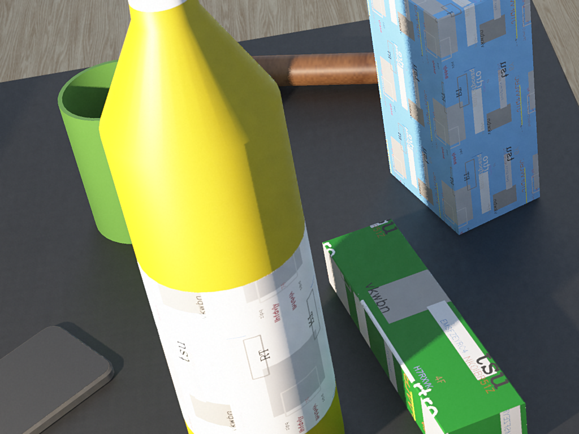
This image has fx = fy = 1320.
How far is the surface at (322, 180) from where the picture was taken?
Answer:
approx. 0.963m
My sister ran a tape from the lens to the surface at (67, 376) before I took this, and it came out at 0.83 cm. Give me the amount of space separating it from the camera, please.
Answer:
About 0.83m, going by the photo. Is 0.83 cm a typo?
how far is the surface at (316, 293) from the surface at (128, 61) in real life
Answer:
approx. 0.172m
